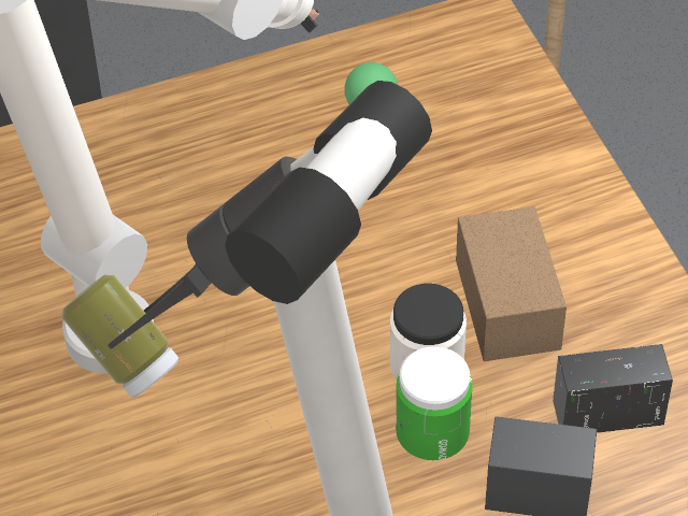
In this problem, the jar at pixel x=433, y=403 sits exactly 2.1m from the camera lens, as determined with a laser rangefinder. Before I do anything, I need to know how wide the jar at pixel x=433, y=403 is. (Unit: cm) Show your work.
Distance = 210.0 cm (your figure)
Edges: (395, 401), (470, 405)
Size in the image = √((470 - 395)² + (405 - 401)²) = 75 px
Focal length ≈ 1960 px
Real size = distance · size in the image / focal length = 210.0 · 75 / 1960 = 8.0 cm
